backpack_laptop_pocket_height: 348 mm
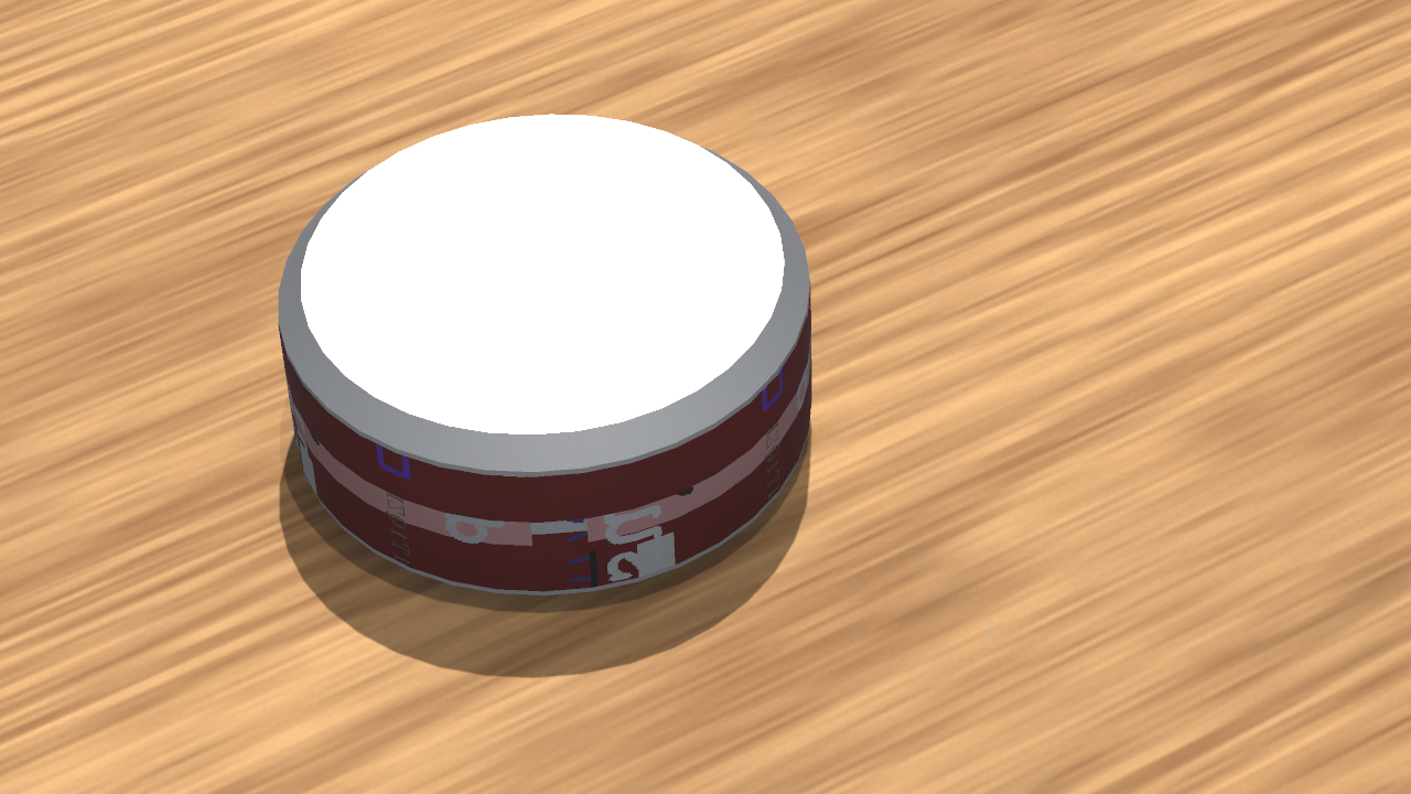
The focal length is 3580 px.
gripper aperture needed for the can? Around 83 mm
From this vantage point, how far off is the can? Around 553 mm
